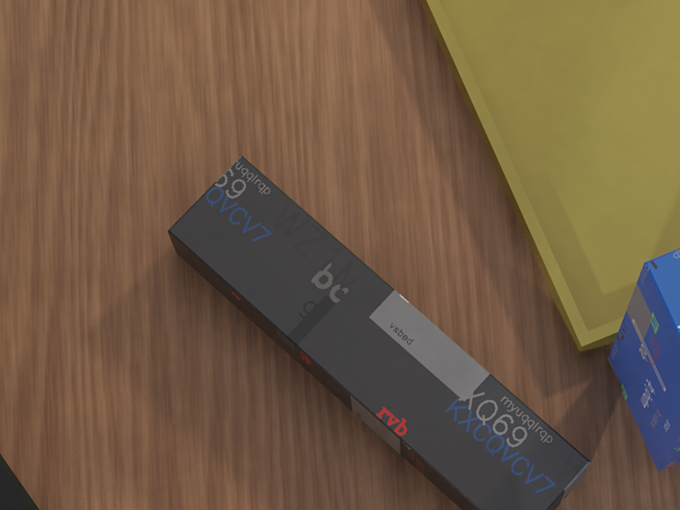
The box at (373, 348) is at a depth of 92.7cm.
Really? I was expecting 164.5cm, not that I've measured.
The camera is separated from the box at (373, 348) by 92.7cm.
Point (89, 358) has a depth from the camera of 96.9cm.
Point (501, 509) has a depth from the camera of 90.6cm.
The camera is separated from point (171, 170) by 99.3cm.
